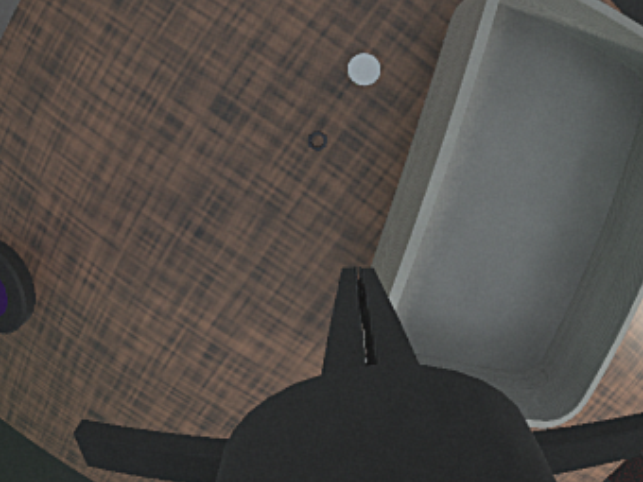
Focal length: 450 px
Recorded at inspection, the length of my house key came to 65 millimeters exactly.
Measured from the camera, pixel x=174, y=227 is 337 millimeters away.
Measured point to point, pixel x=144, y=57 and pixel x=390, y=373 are 309 millimeters apart.
